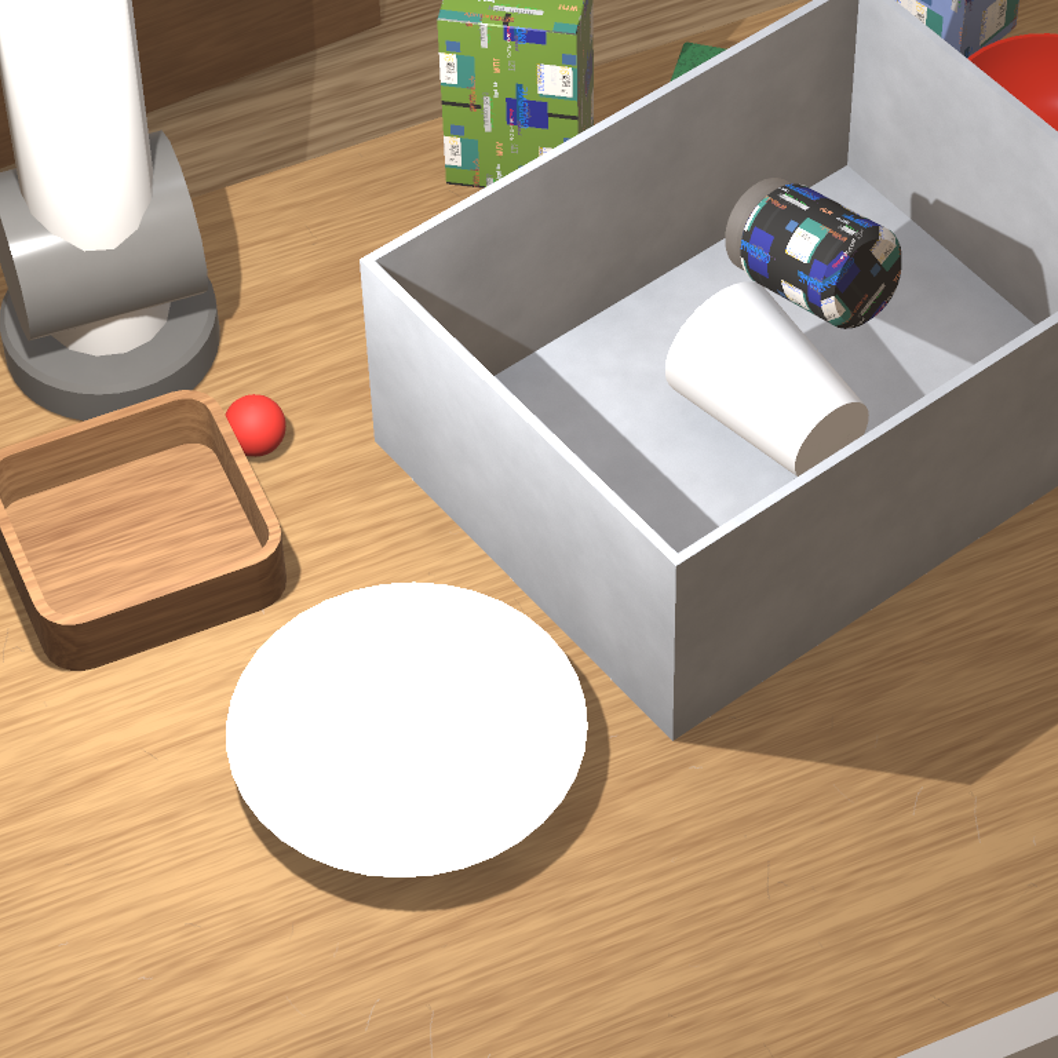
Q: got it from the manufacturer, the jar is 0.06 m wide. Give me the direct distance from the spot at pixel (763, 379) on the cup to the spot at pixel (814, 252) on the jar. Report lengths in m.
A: ~0.08 m
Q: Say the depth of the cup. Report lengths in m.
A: ~1.99 m
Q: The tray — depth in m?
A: ~2.01 m
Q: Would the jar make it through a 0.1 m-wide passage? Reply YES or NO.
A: YES
